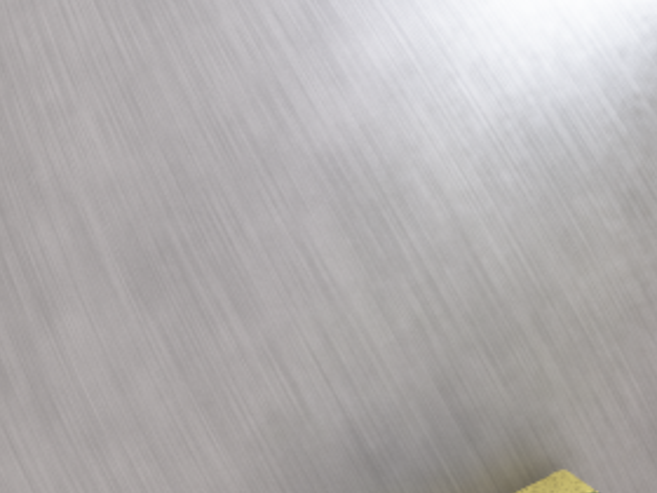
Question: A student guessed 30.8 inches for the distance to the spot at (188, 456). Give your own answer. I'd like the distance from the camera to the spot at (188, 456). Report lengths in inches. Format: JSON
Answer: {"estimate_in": 7.1}

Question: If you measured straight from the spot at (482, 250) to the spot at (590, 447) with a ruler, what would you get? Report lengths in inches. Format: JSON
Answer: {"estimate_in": 2.4}

